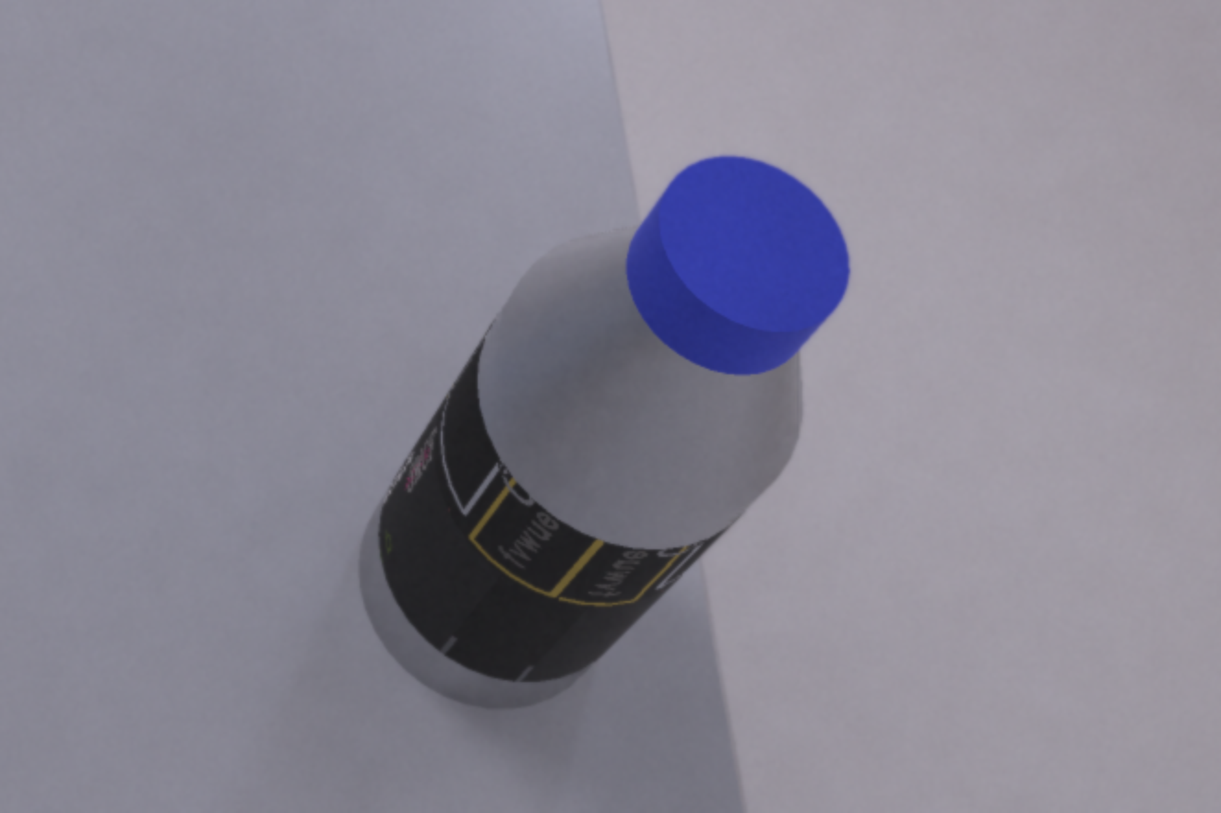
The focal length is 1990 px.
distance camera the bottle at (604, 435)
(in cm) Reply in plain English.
Depth: 30 centimetres.
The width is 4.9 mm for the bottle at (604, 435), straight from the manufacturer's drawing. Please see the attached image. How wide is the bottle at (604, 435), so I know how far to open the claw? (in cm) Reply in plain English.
I think there's been a mix-up: it looks like 4.9 centimetres, not 4.9 mm.
